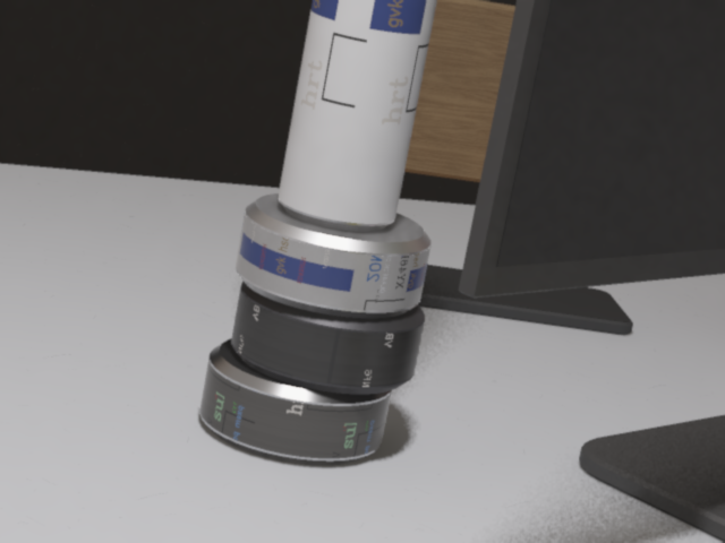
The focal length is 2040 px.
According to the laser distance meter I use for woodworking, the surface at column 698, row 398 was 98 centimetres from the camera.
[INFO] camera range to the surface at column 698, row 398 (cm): 98
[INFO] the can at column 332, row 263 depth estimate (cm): 77.2
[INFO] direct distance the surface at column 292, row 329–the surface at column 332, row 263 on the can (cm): 3.2
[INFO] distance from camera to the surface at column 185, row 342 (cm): 92
